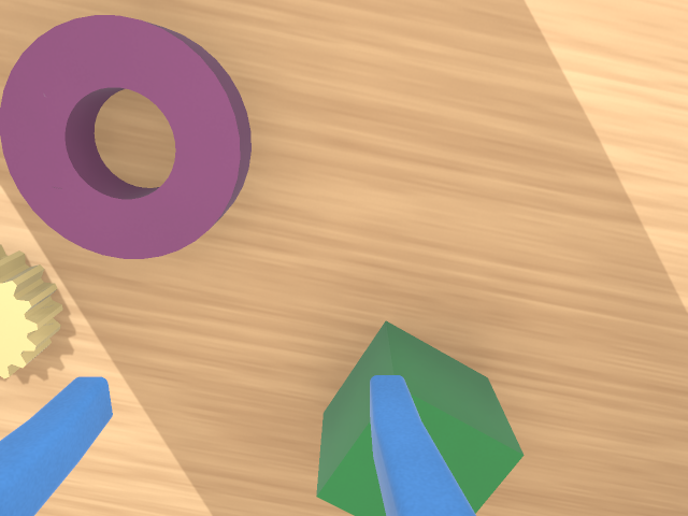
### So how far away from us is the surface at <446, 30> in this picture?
6.6 in.

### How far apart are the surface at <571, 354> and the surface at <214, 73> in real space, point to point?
6 in.

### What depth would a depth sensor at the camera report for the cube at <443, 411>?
6.1 in.

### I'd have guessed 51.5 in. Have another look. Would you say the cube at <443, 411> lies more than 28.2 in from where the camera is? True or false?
False.

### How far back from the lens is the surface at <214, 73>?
6 in.

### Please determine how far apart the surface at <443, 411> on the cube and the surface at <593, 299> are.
3 in.

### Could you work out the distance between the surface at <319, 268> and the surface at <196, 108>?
2.6 in.

